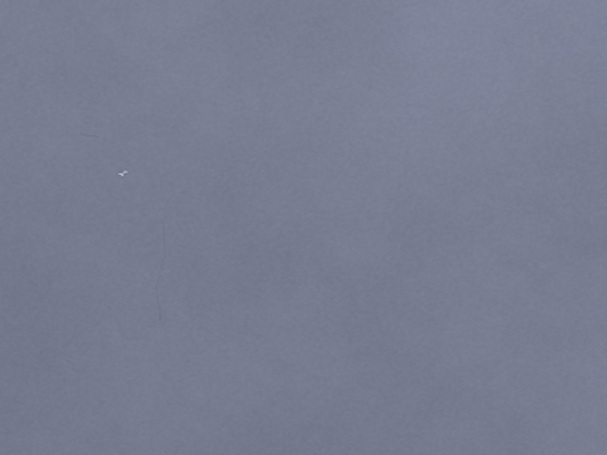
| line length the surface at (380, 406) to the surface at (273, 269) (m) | 0.04 |
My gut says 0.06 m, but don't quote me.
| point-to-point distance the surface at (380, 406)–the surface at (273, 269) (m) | 0.04 |
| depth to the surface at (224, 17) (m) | 1.27 |
